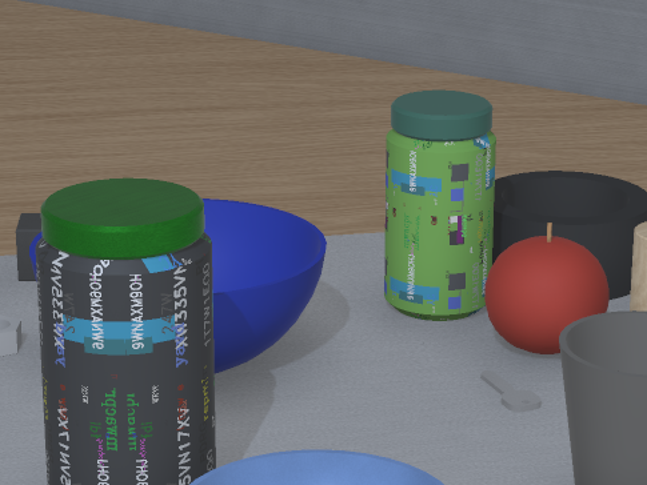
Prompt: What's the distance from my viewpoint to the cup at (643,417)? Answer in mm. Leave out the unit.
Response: 860

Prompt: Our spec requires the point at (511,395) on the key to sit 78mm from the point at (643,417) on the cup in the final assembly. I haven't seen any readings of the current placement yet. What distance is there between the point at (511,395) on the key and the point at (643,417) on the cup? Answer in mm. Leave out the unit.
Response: 172

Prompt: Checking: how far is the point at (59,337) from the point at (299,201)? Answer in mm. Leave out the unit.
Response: 2602

